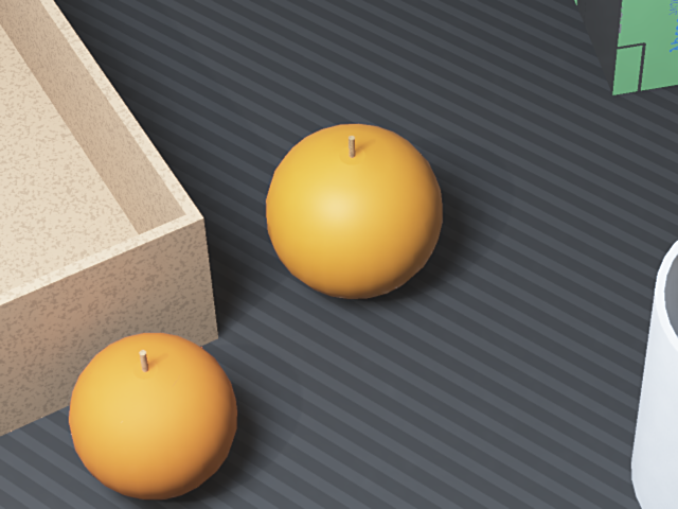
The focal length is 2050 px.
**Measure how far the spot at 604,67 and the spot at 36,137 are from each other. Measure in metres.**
Approx. 0.259 metres.

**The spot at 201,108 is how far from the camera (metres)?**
Approx. 0.93 metres.

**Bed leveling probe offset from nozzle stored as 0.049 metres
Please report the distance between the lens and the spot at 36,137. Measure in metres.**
Approx. 0.917 metres.

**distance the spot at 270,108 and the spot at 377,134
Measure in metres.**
Approx. 0.111 metres.

